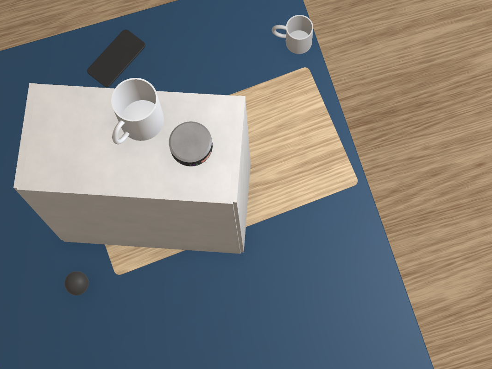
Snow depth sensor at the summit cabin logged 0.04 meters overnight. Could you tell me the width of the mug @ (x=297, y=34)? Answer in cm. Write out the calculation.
Distance ≈ 248.8 cm
Edges: (286, 43), (310, 19)
Size in pixels = √((310 - 286)² + (43 - 19)²) = 34 px
Focal length ≈ 990 px
Real size = distance × size in pixels / focal length = 248.8 × 34 / 990 = 8.5 cm
